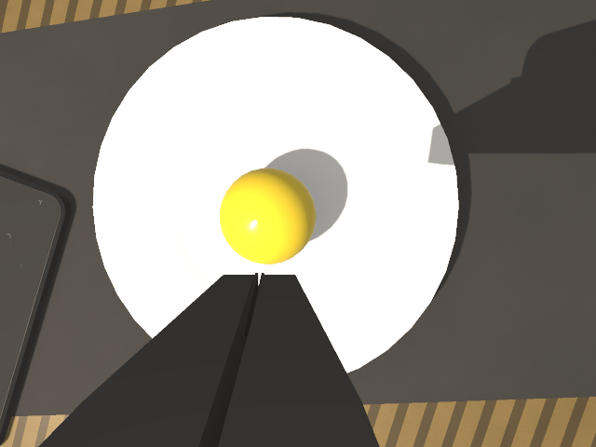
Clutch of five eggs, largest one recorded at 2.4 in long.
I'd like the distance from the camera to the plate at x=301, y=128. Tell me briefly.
I'd estimate 8.4 in.
